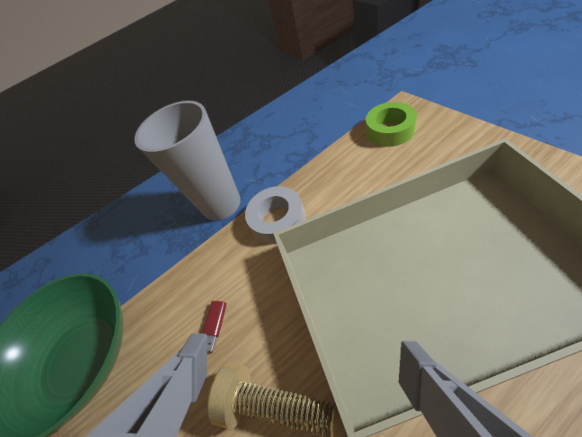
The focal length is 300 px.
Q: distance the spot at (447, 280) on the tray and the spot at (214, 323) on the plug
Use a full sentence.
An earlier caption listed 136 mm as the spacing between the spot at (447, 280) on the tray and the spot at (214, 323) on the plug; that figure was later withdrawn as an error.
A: The direct distance between the spot at (447, 280) on the tray and the spot at (214, 323) on the plug works out to 190 mm.
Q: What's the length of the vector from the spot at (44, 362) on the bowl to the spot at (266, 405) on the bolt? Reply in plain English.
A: Straight-line distance, the spot at (44, 362) on the bowl to the spot at (266, 405) on the bolt: 224 mm.
